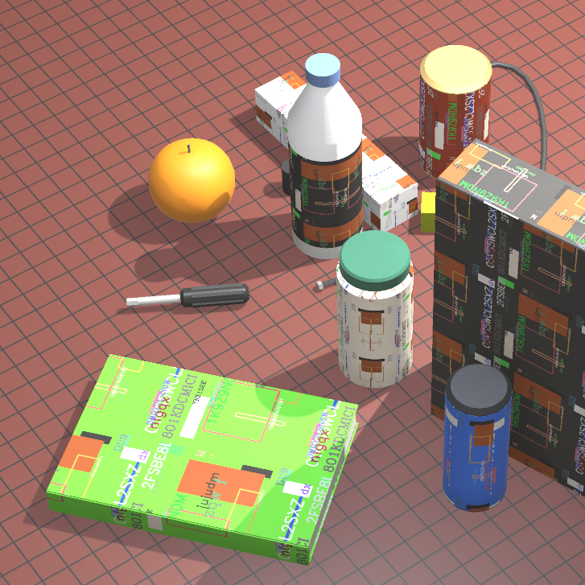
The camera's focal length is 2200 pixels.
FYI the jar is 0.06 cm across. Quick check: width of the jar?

That 0.06 cm doesn't fit this picture. I'd estimate 0.06 m.

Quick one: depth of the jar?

1.82 m

